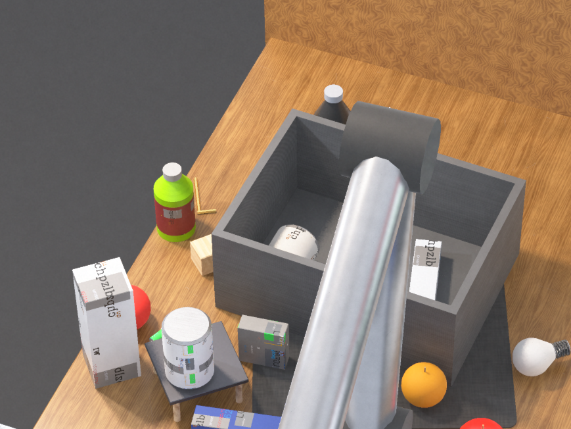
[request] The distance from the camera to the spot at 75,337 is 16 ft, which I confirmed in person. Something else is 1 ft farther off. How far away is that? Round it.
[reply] 17 ft
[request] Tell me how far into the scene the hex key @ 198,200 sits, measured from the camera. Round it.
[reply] 14 ft
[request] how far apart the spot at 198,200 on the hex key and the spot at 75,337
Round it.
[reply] 3 ft
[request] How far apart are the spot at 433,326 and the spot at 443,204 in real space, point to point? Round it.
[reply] 1 ft
